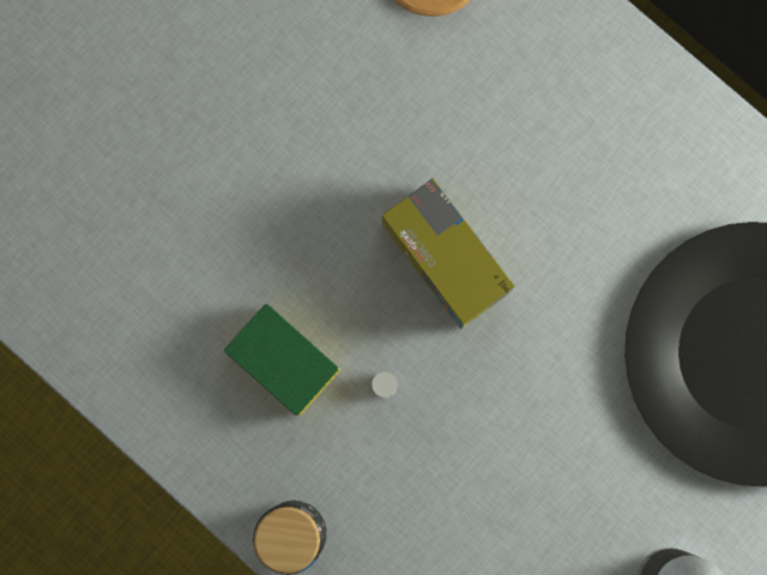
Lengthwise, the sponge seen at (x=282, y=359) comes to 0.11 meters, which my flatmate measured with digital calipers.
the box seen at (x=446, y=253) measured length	0.15 meters
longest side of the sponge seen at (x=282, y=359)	0.11 meters
